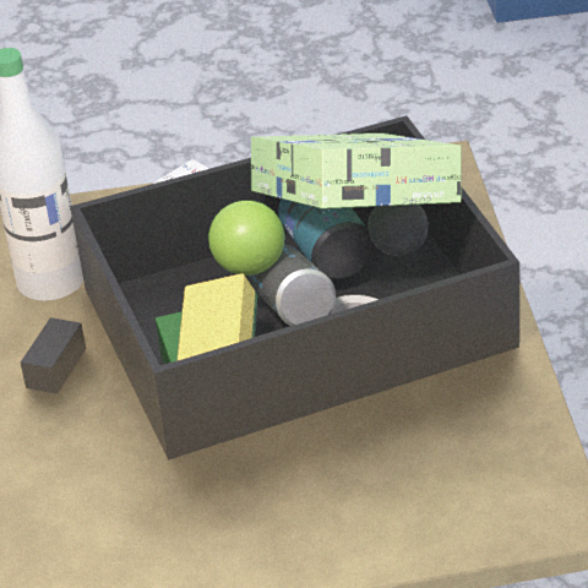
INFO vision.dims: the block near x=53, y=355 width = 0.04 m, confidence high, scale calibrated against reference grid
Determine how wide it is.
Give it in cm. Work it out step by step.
True span ≈ 4.0 cm (given)
Answer: 4.0 cm
